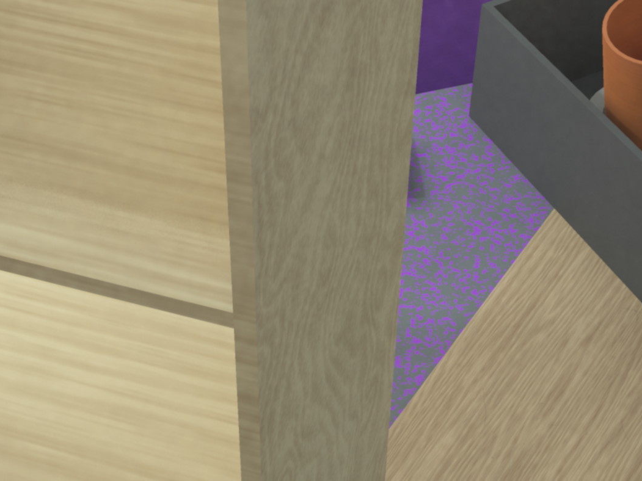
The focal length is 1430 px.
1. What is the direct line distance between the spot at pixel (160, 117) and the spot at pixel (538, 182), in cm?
68.2
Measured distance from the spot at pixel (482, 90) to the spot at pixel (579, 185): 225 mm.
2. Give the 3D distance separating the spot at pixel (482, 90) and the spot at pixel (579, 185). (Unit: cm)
22.5
